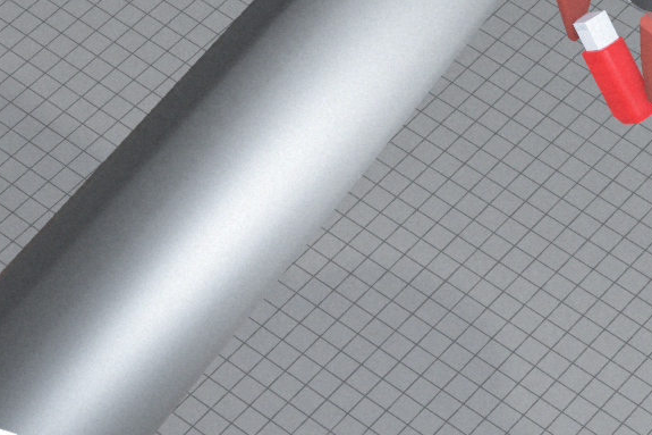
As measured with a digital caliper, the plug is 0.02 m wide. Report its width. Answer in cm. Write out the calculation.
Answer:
True size = 2.0 cm, as given
No estimate is needed, so the answer is 2.0 cm.
